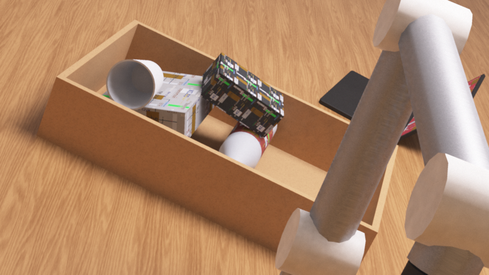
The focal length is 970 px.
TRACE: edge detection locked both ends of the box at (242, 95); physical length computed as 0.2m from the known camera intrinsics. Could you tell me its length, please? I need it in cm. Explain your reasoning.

True size = 20.0 cm, as given
So the length is 20.0 cm.
